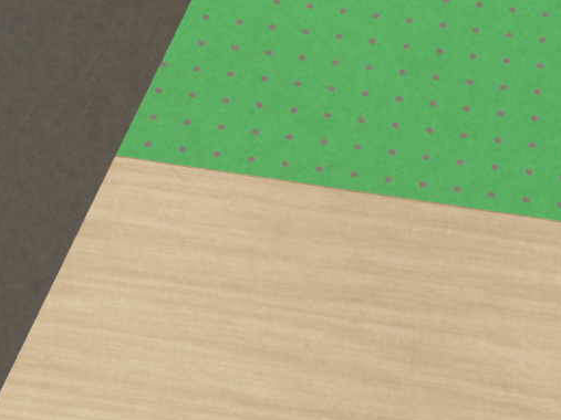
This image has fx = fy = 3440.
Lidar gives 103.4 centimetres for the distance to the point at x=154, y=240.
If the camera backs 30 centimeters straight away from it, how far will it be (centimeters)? 133.4
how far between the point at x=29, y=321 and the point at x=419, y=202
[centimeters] 20.6
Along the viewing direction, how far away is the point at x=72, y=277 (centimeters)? 102.4
